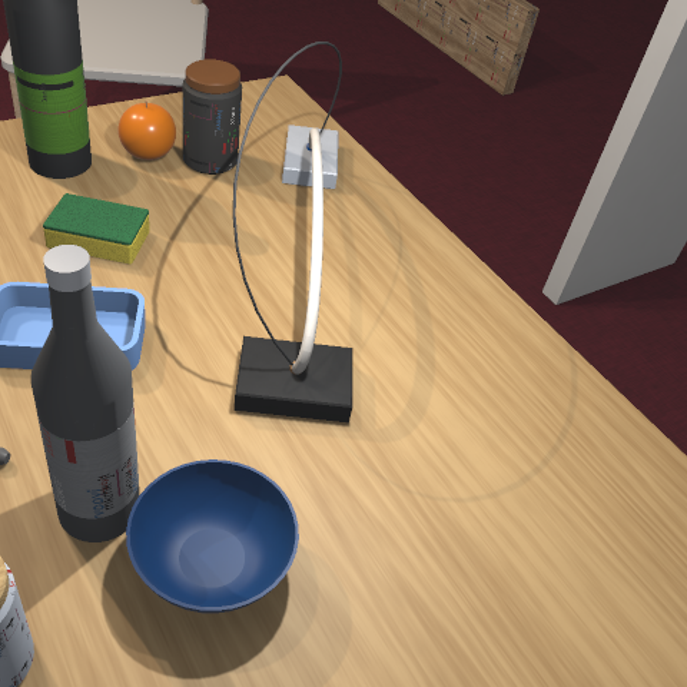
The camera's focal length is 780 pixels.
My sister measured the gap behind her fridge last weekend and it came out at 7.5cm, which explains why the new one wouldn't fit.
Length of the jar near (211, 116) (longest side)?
15.4cm.

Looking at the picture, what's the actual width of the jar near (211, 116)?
7.8cm.

